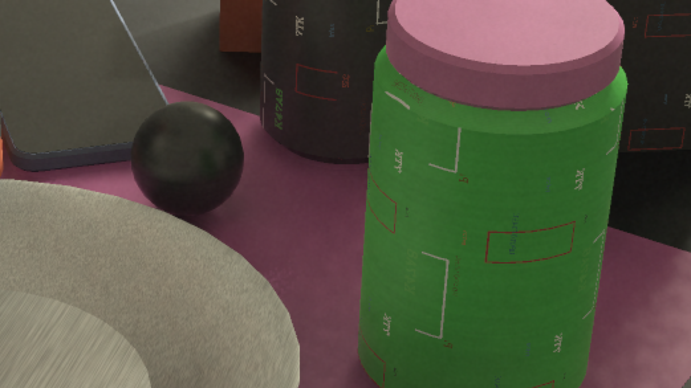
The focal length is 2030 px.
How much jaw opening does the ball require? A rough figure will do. About 4 centimeters.
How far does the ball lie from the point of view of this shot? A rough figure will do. About 74 centimeters.
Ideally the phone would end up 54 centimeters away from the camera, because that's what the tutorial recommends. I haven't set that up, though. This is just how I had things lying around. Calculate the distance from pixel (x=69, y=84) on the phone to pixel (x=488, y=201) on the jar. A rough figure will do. About 28 centimeters.
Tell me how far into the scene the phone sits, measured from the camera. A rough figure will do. About 84 centimeters.
